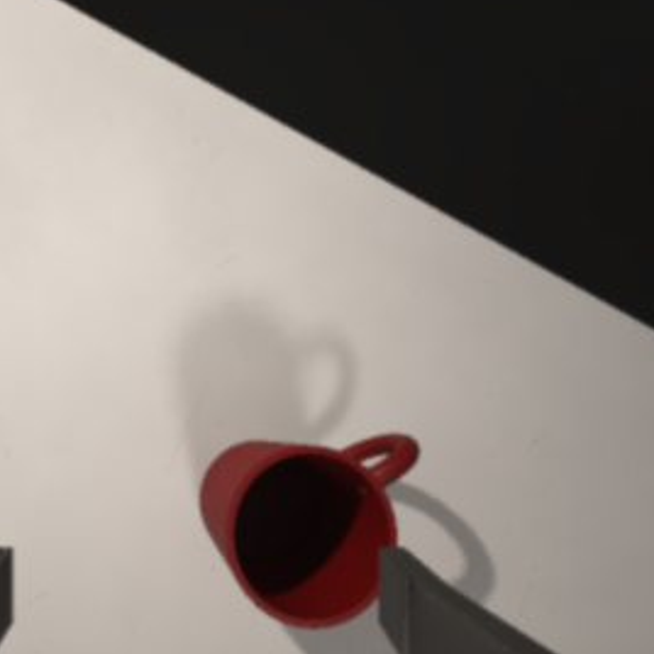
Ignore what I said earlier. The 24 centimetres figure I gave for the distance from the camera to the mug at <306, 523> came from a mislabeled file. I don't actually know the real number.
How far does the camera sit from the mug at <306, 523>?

30 centimetres

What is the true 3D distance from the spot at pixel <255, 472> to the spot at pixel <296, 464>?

10.6 centimetres

